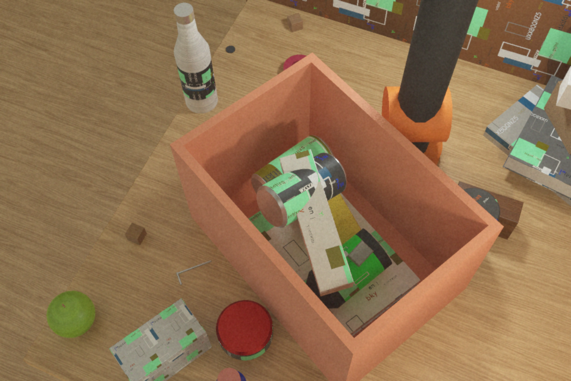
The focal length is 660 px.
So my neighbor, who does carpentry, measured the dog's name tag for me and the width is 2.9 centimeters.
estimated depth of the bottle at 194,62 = 109.4 centimeters
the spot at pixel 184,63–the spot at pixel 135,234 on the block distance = 29.3 centimeters
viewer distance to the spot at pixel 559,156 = 108.5 centimeters
